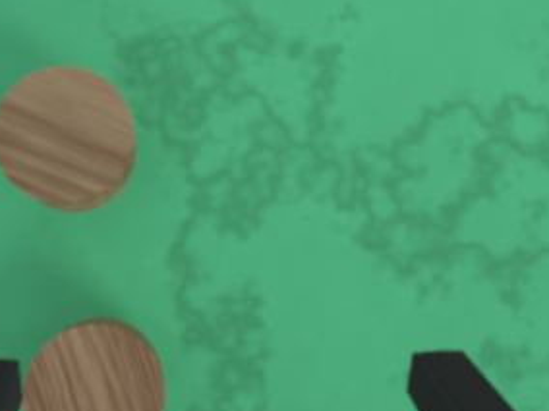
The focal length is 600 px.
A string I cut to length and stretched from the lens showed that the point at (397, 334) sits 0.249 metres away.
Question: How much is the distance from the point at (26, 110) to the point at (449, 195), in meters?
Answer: 0.172 metres

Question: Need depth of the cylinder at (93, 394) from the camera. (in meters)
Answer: 0.196 metres

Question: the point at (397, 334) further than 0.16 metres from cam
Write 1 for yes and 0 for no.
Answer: 1

